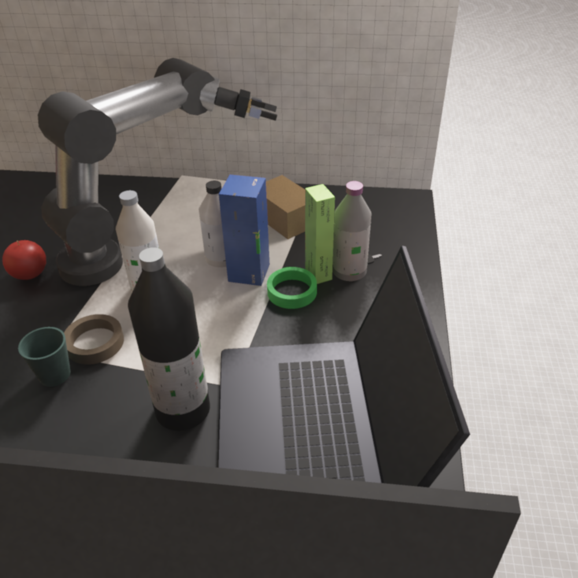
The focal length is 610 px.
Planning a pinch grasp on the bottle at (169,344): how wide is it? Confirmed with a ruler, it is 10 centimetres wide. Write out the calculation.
Real size = 10.0 cm (given)
There's nothing to calculate: the width is 10.0 cm.
